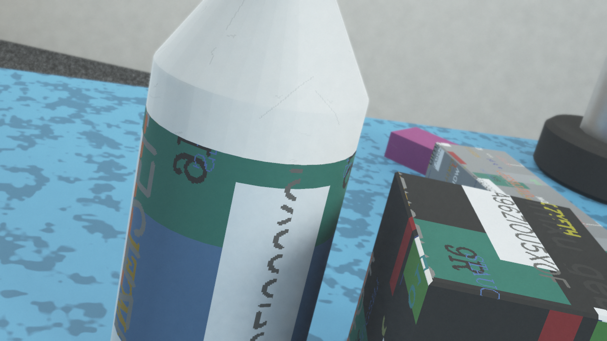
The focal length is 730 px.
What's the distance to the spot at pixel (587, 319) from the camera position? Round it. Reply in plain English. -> The range from the camera to the spot at pixel (587, 319) is 16 centimeters.
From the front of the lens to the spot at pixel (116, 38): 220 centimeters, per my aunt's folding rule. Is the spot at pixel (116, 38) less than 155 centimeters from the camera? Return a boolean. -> False
